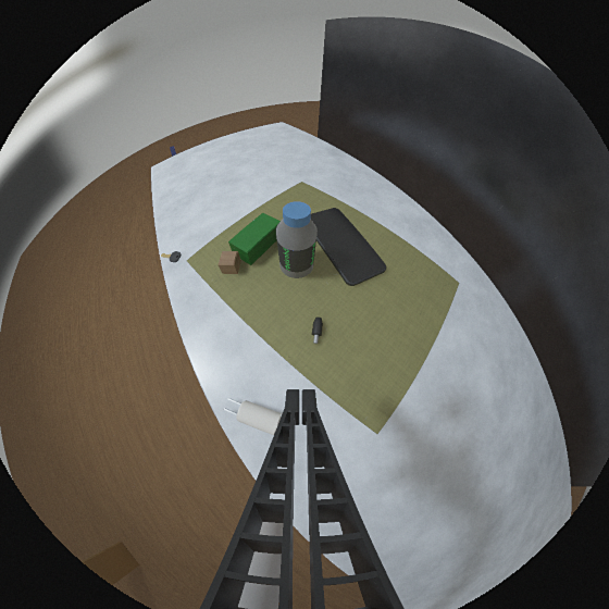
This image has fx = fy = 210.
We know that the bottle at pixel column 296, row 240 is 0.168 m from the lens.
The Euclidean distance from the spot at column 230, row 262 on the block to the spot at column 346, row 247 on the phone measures 0.127 m.
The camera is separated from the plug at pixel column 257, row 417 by 0.143 m.
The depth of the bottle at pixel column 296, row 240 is 0.168 m.
